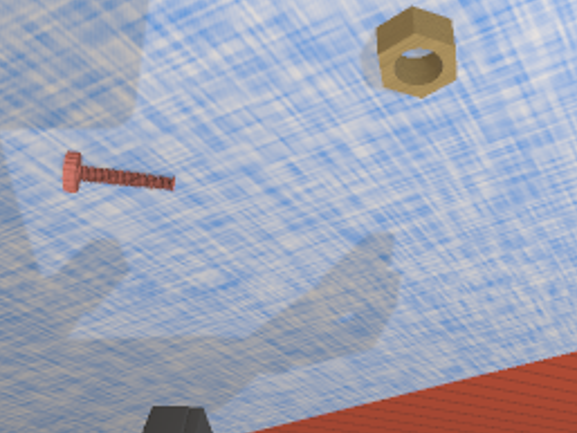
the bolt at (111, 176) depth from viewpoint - 237 mm
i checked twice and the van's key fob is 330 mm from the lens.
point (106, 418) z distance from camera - 415 mm
